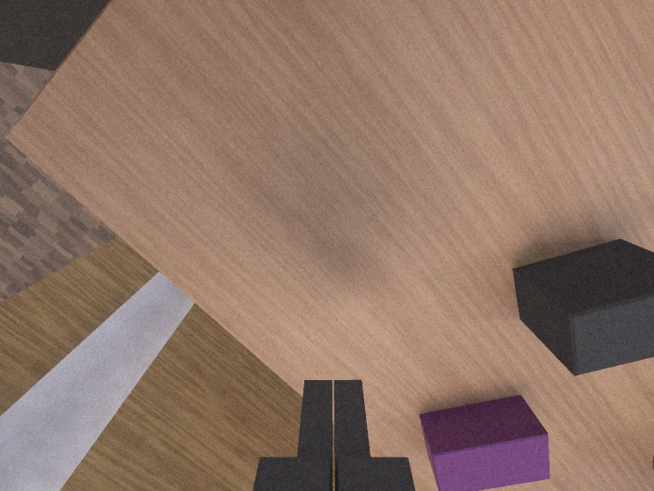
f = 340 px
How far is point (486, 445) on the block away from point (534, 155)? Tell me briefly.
Around 15.8 centimetres, point to point.

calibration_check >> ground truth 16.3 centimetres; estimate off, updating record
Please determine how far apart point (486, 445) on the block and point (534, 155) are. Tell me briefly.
The answer is 16.3 centimetres.

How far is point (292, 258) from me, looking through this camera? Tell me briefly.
The depth is 18.8 centimetres.

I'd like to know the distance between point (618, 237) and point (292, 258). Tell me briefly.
17.7 centimetres

